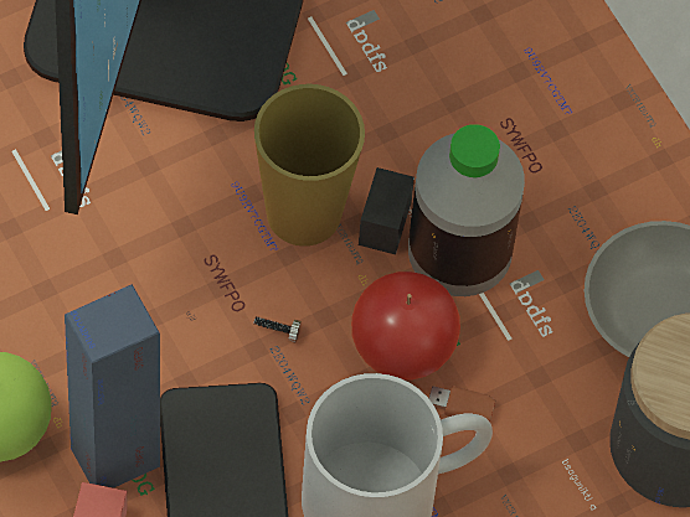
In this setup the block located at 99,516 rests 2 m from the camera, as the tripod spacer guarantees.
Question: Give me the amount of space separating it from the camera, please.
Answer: 2 m

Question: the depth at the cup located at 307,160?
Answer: 2.1 m

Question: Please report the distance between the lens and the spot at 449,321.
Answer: 2.04 m

